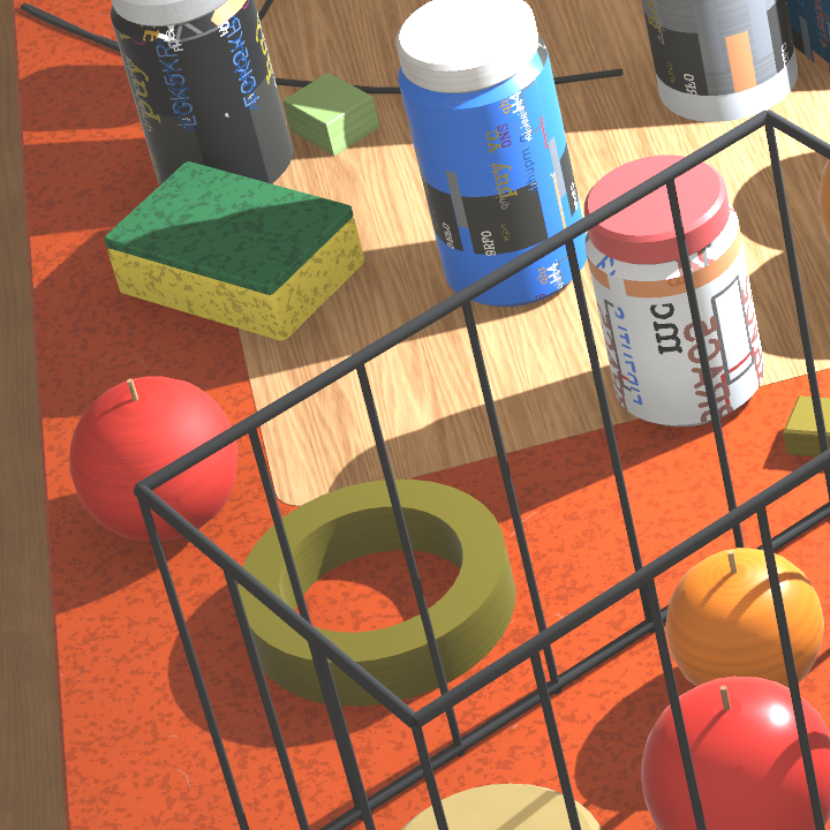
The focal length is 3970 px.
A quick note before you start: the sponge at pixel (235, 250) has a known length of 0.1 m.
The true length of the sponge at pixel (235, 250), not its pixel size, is 0.1 m.
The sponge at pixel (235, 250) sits 1.6 m from the camera.
